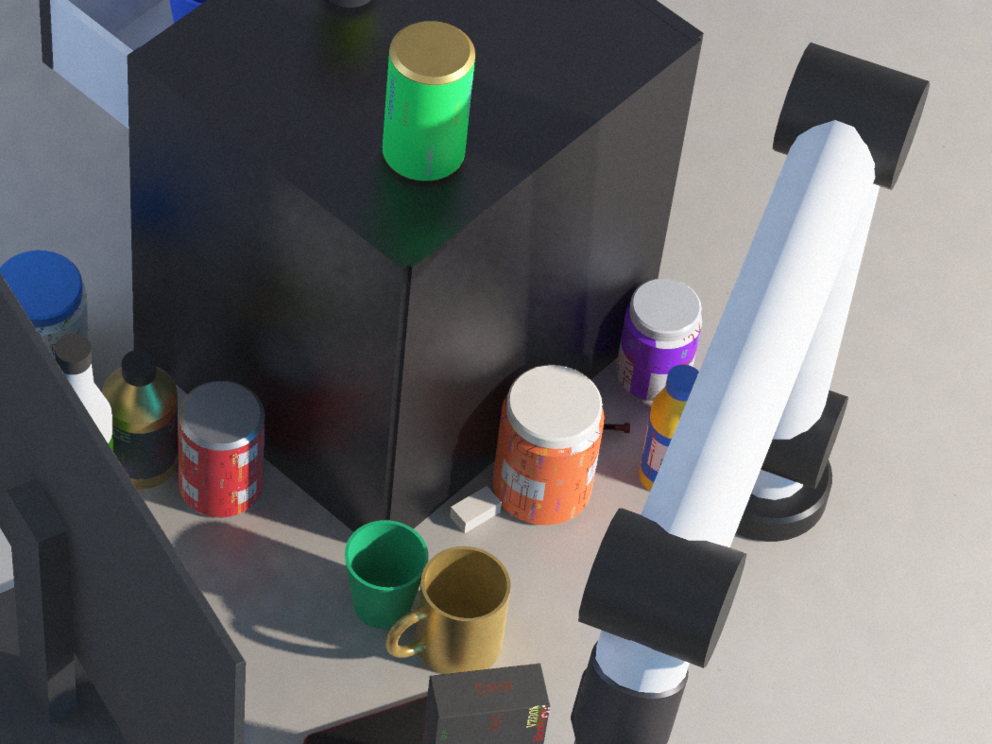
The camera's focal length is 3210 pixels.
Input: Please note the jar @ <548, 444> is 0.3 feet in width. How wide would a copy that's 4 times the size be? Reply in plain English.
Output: Going by the figure you gave, it's 1.2 feet.
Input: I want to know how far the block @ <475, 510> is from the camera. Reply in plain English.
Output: 9.7 feet.
